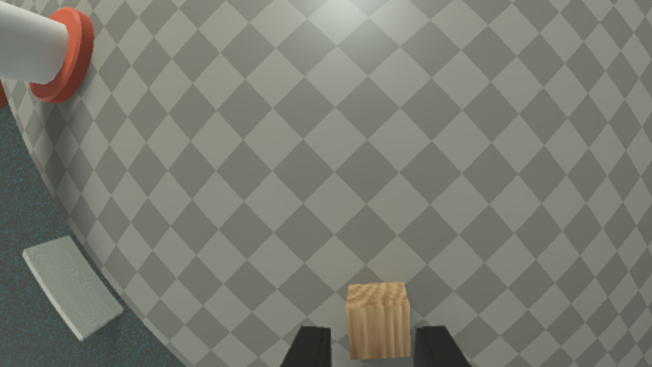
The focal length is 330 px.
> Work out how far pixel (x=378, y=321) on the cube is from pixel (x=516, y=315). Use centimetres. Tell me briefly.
Approximately 11.7 centimeters.
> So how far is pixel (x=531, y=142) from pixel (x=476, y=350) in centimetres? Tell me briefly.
~16.3 centimeters
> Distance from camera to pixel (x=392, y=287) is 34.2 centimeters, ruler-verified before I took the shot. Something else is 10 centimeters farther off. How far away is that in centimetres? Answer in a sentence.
That would be 44.2 centimeters.
